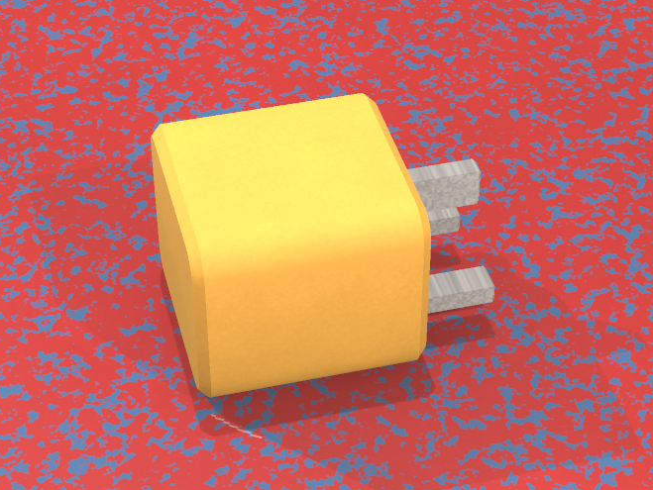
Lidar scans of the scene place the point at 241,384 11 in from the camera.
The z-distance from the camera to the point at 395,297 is 11 in.
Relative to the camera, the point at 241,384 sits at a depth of 11 in.
